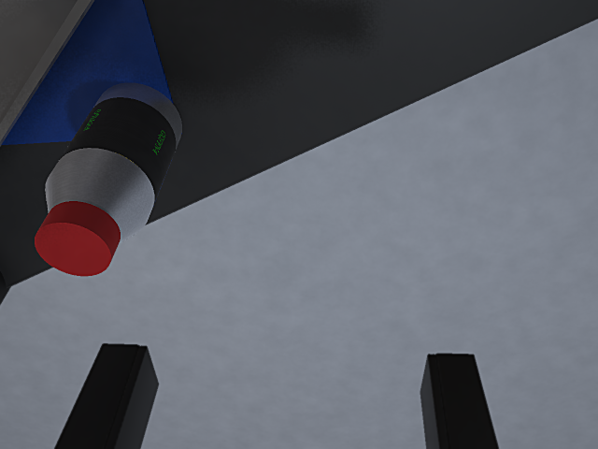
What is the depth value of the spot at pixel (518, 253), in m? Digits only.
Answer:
1.375
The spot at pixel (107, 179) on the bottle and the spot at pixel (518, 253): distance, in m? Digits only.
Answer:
1.288
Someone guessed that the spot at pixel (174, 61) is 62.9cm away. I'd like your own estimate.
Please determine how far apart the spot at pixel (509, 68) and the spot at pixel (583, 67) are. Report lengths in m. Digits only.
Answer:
0.135
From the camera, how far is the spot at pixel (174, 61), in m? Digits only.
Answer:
0.287
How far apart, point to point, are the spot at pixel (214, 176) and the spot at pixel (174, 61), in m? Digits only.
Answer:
0.071
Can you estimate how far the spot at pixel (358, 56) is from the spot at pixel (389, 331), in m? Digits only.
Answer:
1.394
